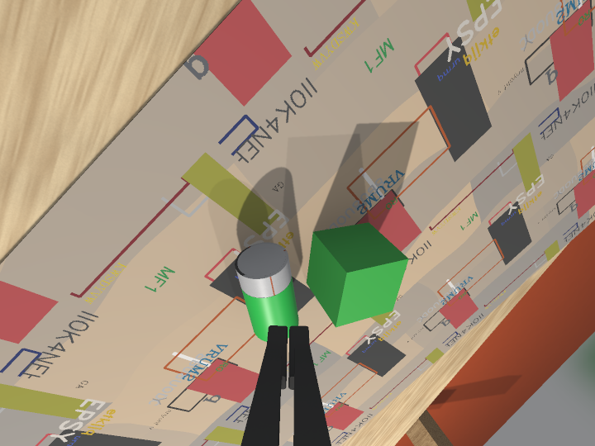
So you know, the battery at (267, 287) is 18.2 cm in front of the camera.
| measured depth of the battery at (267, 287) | 18.2 cm |
